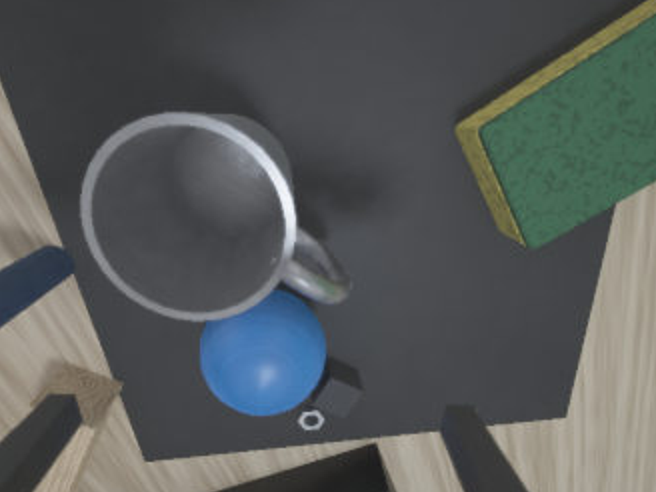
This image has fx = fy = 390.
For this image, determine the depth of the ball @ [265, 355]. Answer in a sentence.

The depth is 6.7in.

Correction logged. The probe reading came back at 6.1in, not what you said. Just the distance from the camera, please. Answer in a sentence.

The answer is 6.1in.

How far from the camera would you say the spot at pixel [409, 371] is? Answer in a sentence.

The depth is 9.2in.

